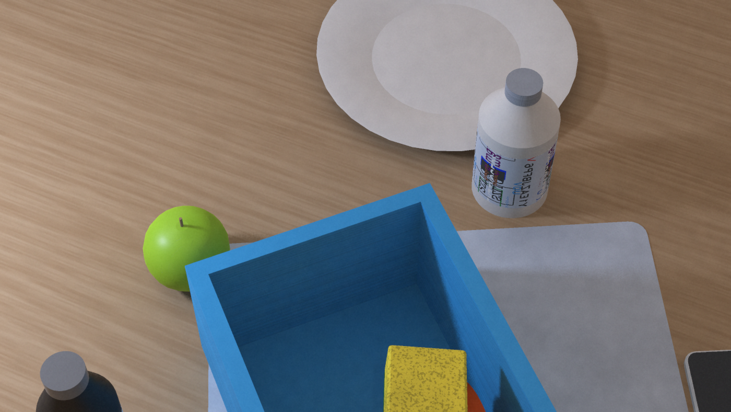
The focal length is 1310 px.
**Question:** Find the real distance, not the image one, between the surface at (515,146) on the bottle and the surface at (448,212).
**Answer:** ~11.1 cm.

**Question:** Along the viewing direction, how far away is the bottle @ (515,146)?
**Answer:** ~106.7 cm.

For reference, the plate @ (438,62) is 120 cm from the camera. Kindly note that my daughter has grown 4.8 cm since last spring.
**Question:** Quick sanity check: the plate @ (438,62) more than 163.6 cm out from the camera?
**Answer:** Nope.

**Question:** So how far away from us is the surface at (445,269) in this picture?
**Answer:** ~96.5 cm.

